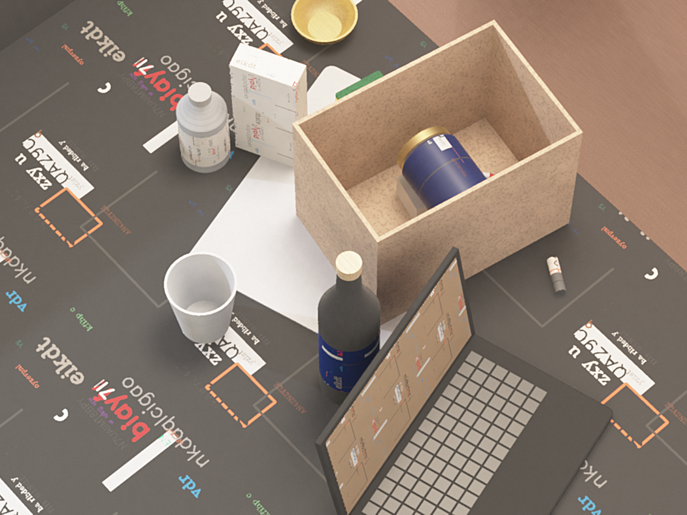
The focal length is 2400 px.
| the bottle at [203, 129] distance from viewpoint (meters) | 3.1 |
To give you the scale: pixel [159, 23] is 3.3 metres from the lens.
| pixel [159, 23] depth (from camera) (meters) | 3.3 |
